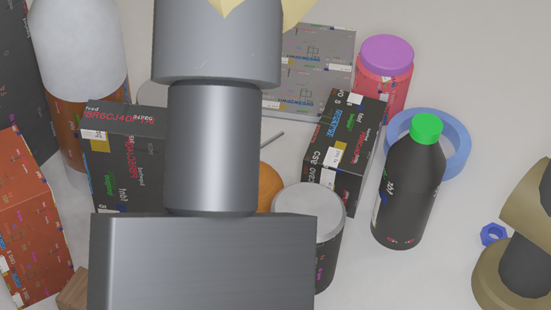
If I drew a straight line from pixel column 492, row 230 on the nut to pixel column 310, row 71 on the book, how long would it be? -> Looks like 12.4 in.
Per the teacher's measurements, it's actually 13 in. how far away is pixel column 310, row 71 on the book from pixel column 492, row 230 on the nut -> Straight line: 13 in.
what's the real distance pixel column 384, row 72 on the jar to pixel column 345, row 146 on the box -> Straight line: 4.8 in.
